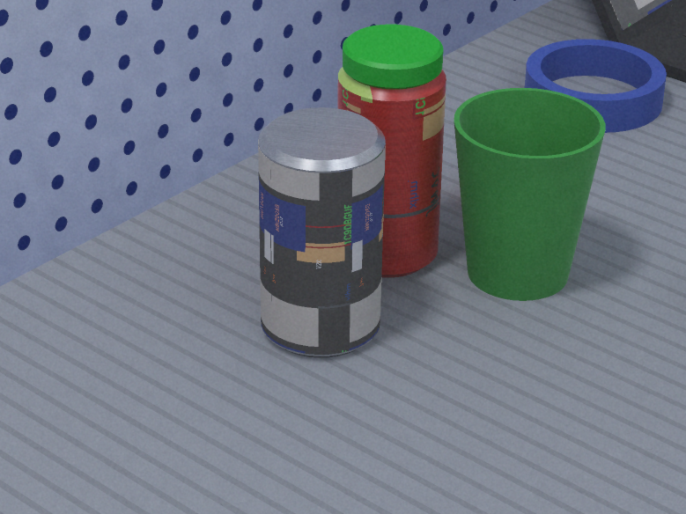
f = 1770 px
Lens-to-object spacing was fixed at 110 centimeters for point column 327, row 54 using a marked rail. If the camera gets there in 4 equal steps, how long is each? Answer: 27.5 centimeters
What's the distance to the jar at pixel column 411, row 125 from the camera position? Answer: about 71 centimeters
